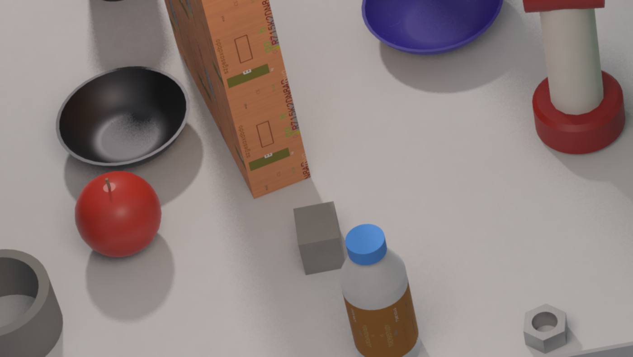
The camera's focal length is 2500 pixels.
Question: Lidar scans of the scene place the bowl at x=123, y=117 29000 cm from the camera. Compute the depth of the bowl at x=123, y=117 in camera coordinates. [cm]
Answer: I think there's been a mix-up: it looks like 219 cm, not 29000 cm.

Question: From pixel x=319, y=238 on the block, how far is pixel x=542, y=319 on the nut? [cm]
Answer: 19 cm

